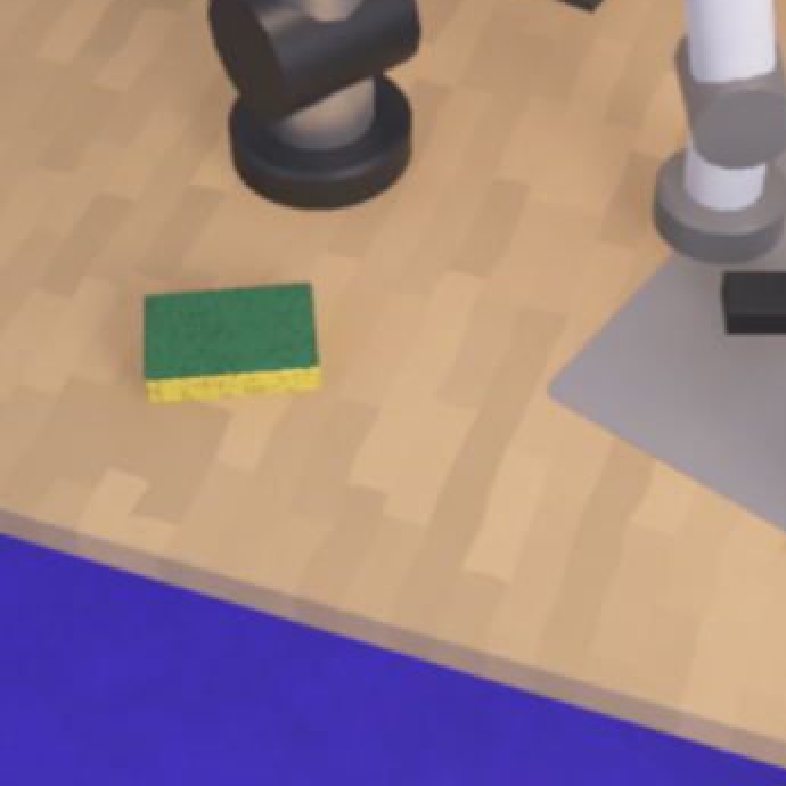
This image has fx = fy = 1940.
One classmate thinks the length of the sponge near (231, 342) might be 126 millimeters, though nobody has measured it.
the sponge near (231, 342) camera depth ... 1173 millimeters
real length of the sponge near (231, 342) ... 103 millimeters
